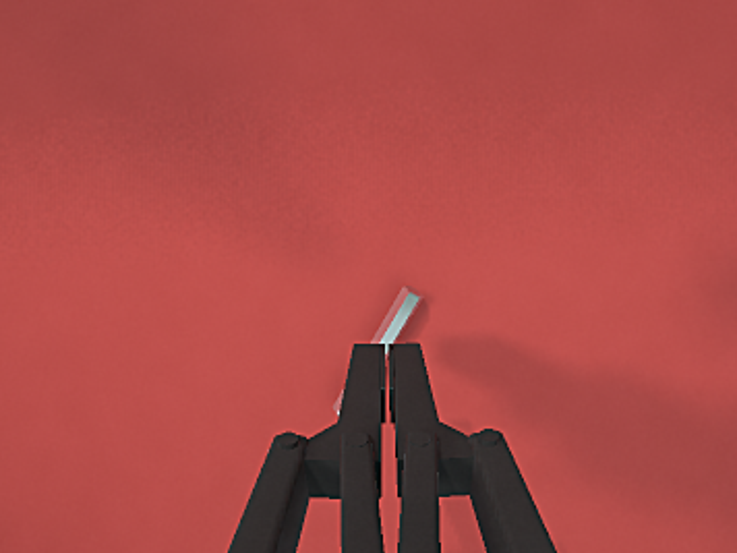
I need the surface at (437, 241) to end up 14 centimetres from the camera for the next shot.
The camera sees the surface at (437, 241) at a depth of 18.1 centimetres.
